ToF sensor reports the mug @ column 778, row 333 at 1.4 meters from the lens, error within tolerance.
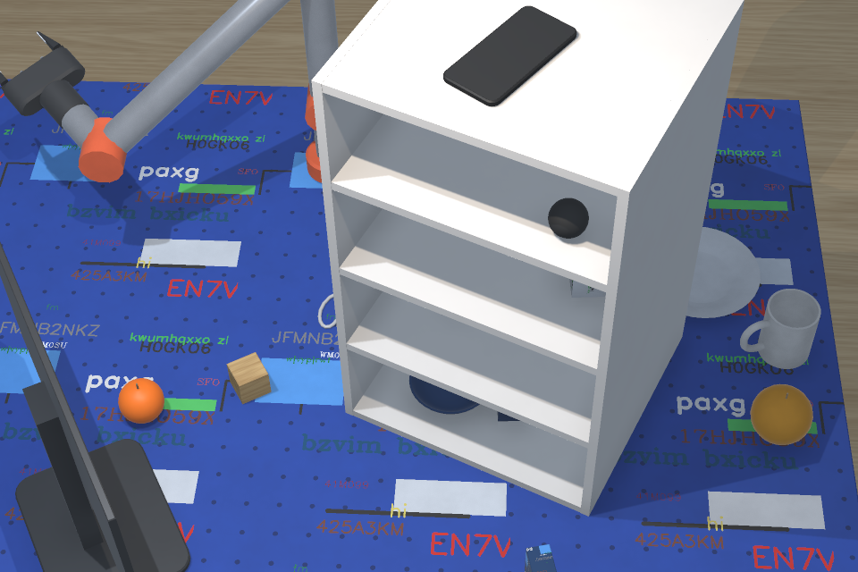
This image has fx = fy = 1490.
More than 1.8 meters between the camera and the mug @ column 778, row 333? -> No
